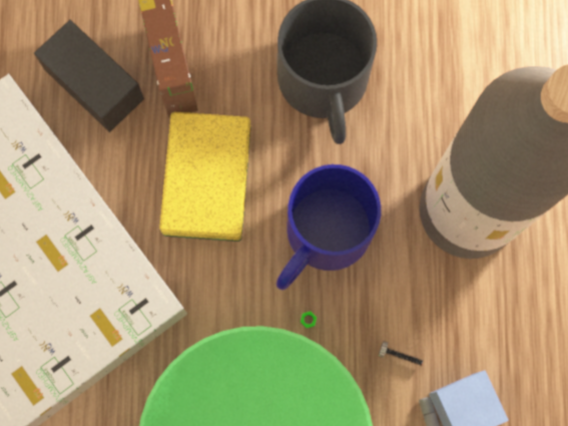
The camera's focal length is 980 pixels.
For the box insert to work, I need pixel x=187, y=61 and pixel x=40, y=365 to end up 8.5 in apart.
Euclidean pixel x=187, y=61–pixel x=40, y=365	11.8 in.
